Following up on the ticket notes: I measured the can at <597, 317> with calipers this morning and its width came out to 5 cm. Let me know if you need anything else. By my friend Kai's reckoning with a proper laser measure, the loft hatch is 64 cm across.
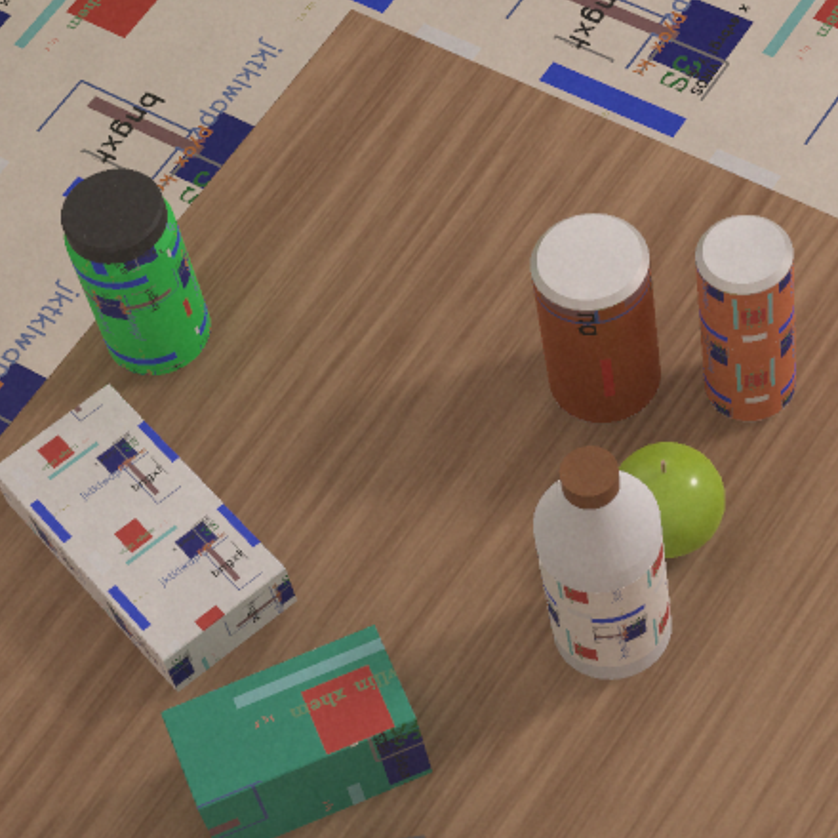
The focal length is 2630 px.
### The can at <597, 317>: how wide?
5 cm.

